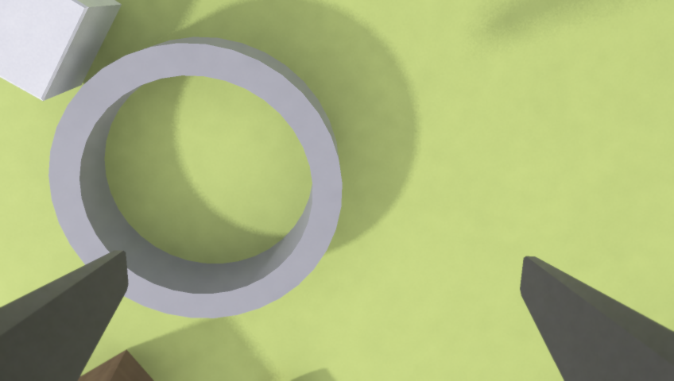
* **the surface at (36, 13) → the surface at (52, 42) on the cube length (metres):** 0.009
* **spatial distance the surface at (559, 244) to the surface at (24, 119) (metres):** 0.205
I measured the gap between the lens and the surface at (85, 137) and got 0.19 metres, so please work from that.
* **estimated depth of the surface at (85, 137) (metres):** 0.19
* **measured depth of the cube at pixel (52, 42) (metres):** 0.173
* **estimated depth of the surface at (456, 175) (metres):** 0.224
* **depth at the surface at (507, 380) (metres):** 0.255
